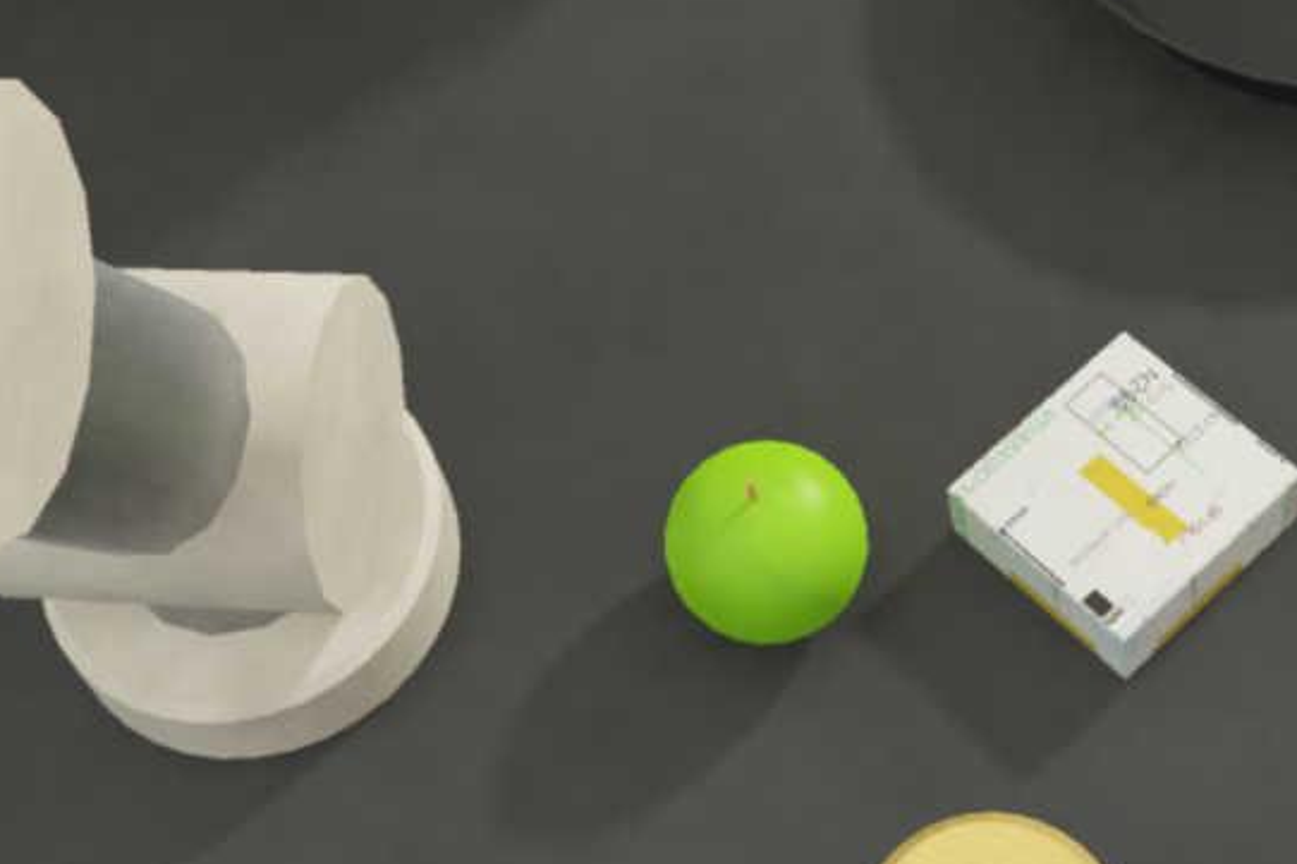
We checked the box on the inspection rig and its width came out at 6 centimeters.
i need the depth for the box 63.8 centimeters
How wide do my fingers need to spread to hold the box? 6 centimeters
